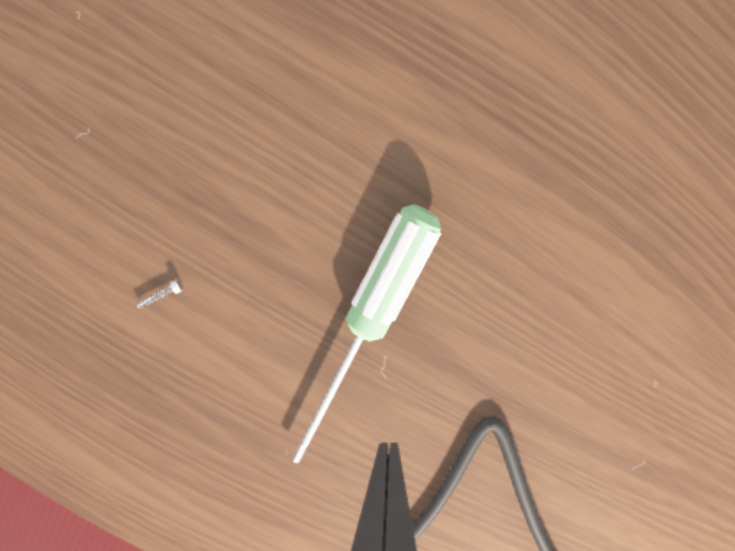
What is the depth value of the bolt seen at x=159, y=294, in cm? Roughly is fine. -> 23 centimeters
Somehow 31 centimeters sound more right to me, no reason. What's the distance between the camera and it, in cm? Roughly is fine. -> 23 centimeters
